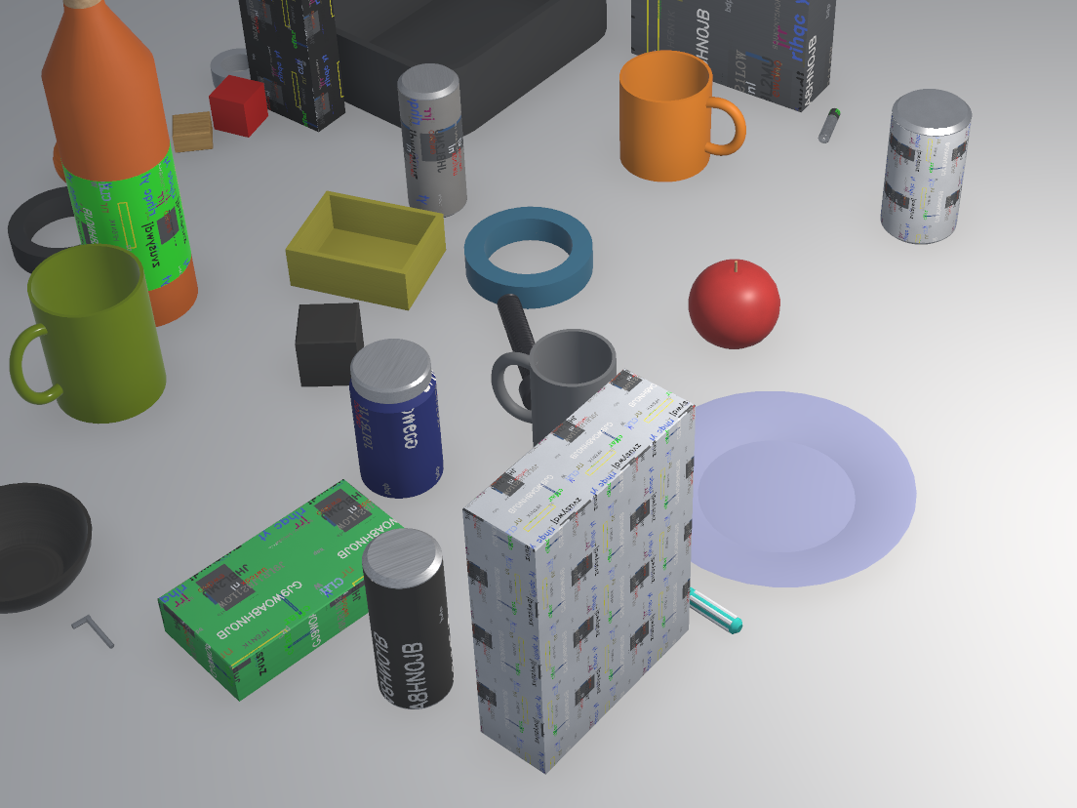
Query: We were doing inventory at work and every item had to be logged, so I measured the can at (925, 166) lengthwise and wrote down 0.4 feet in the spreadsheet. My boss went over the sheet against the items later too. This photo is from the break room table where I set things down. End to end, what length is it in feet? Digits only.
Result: 0.4
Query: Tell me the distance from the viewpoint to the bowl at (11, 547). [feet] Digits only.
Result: 4.5
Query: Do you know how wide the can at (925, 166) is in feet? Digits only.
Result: 0.2
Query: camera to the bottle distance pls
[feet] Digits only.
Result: 4.7
